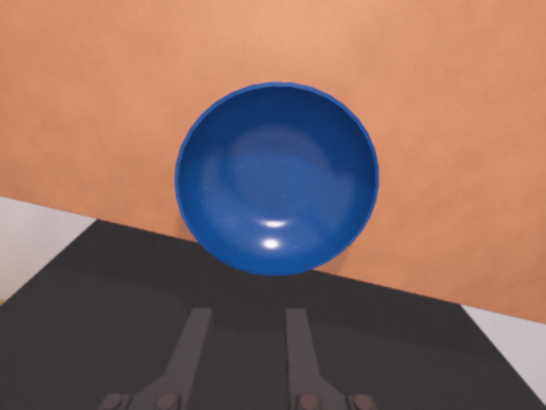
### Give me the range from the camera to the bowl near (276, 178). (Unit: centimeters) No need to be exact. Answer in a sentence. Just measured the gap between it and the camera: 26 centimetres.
The camera sees the bowl near (276, 178) at a depth of 26 centimetres.

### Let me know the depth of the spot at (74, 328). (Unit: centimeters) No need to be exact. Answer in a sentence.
The depth of the spot at (74, 328) is 32 centimetres.

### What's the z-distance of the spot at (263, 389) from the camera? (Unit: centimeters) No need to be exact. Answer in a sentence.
The spot at (263, 389) is at a depth of 32 centimetres.

